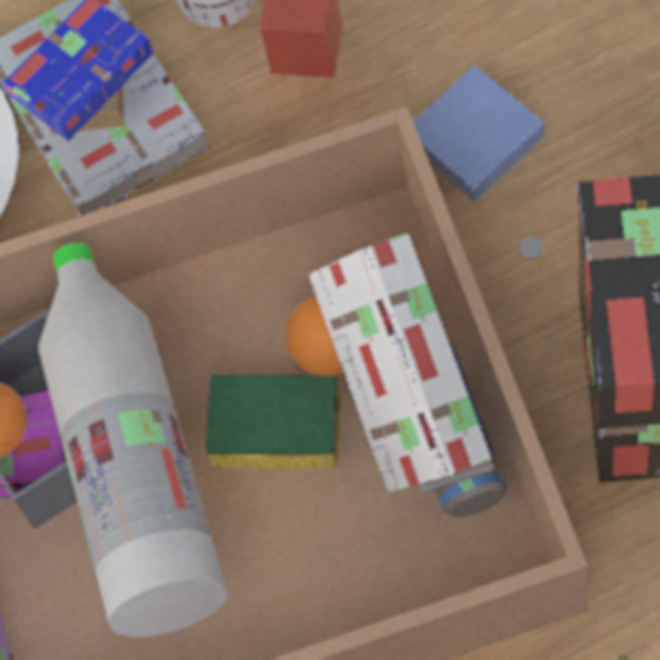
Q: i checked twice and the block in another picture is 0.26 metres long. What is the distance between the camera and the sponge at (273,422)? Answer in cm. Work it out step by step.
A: Physical size ≈ 10.2 cm
Edge pixels: (208, 422), (337, 422)
Apparent size = 337 − 208 = 129 px
Focal length ≈ 2330 px
Distance = focal length × physical size ÷ apparent size = 2330 × 10.2 ÷ 129 = 184.2 cm
